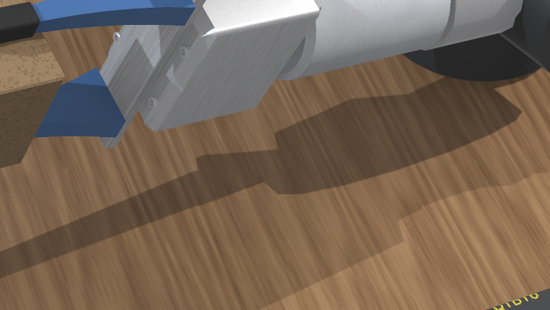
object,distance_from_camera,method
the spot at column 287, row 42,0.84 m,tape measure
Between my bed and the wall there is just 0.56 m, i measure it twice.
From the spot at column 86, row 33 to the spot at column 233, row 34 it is 0.18 m.
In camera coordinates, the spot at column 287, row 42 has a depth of 0.84 m.
